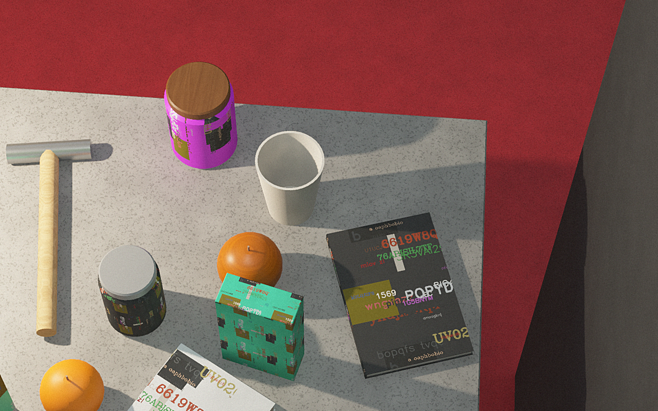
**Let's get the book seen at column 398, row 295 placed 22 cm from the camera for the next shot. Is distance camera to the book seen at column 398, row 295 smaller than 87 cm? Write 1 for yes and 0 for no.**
0

